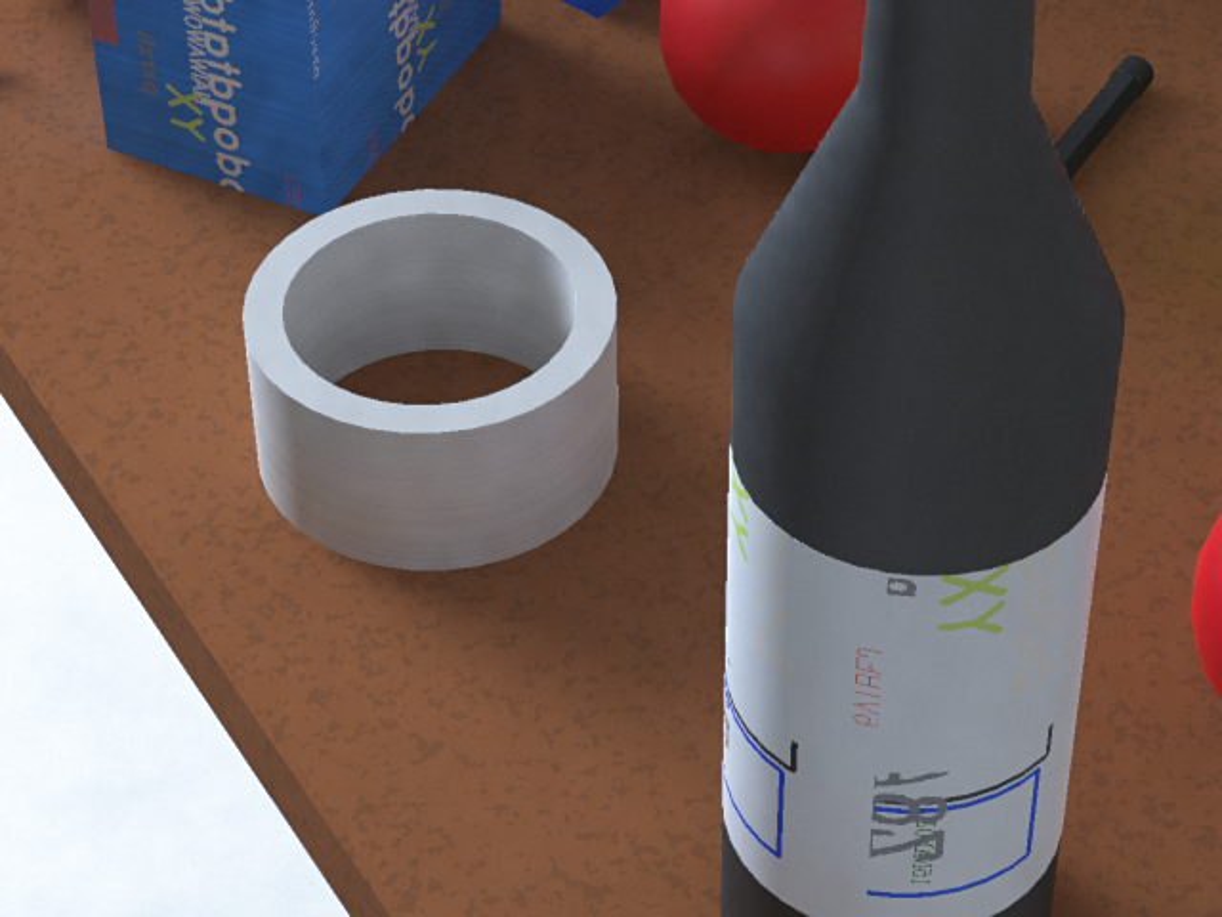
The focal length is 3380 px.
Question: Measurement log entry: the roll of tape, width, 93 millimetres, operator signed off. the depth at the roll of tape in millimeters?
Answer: 918 millimetres

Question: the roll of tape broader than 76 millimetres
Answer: yes

